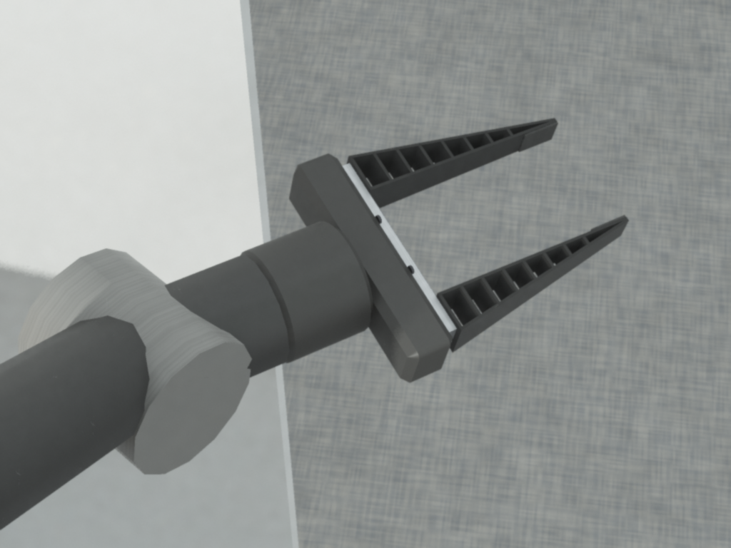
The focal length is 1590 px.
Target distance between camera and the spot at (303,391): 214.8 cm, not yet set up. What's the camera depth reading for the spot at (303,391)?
Approximately 190.3 cm.

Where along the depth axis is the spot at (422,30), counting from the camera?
Approximately 227.7 cm.

